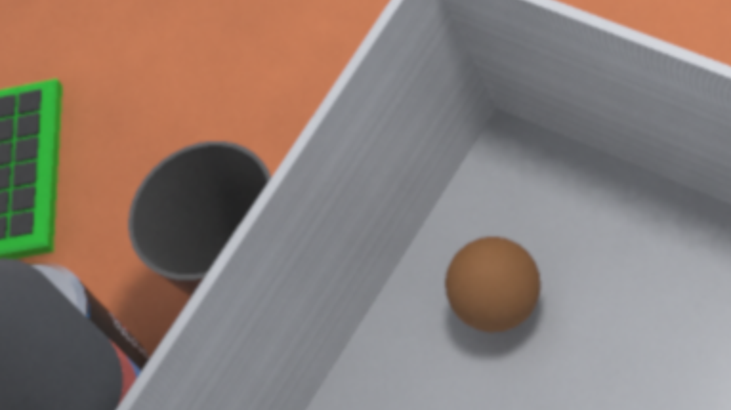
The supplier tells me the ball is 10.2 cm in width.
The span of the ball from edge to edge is 10.2 cm.
